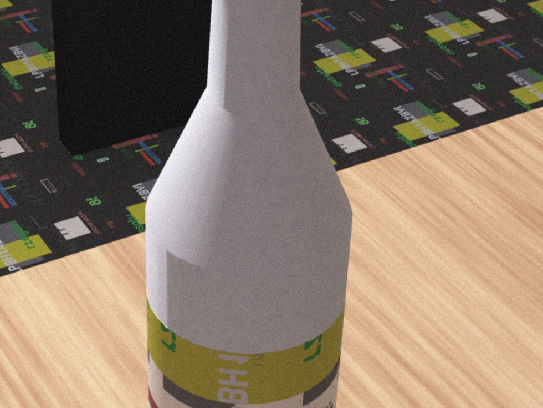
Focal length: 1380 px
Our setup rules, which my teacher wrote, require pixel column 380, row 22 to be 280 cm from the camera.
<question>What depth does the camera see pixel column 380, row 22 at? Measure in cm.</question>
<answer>243.4 cm.</answer>
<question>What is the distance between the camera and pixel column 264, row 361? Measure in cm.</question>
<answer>49.8 cm.</answer>
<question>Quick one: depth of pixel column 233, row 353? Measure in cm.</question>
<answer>49.6 cm.</answer>
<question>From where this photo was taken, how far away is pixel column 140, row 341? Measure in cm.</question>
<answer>72.5 cm.</answer>
